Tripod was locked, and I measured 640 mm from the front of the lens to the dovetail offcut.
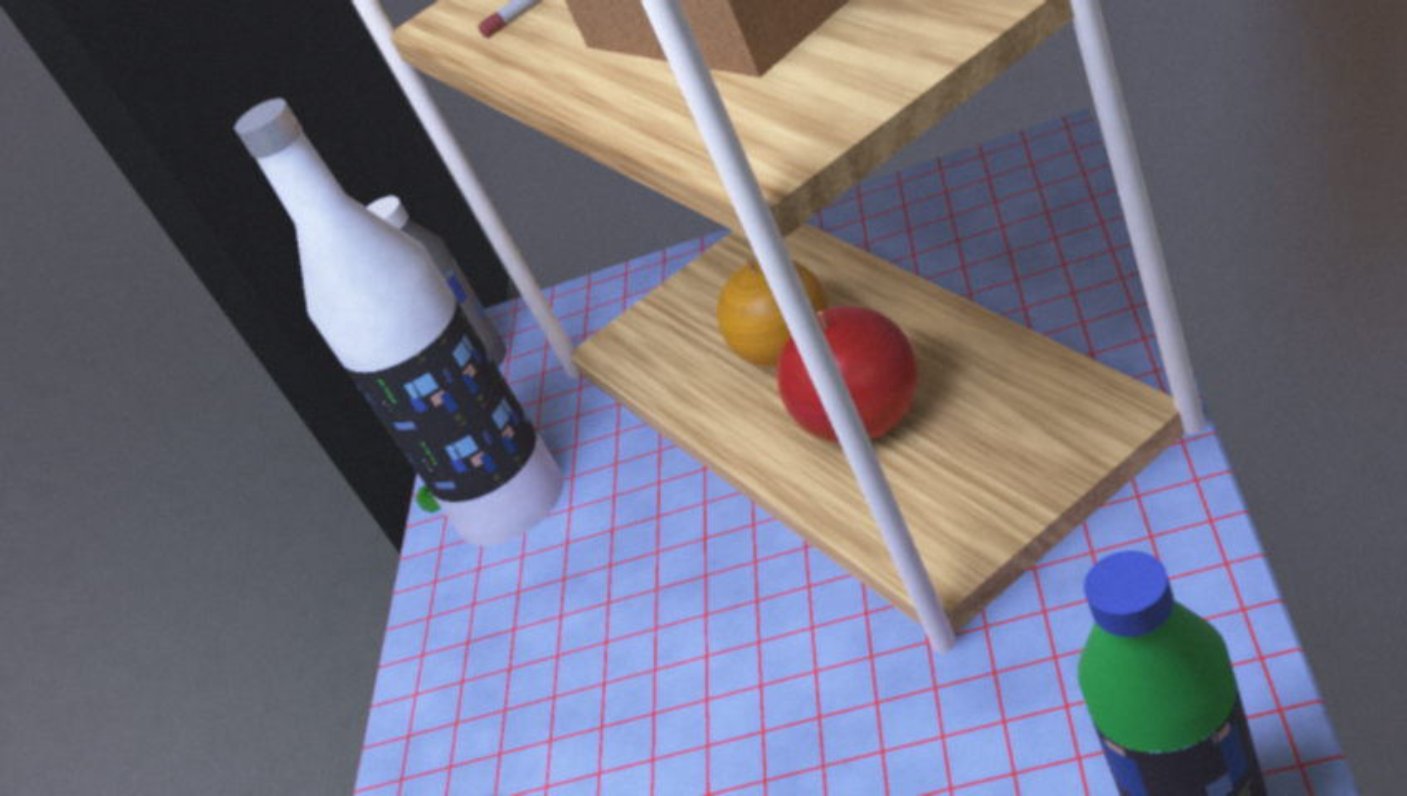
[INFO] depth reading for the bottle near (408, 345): 897 mm
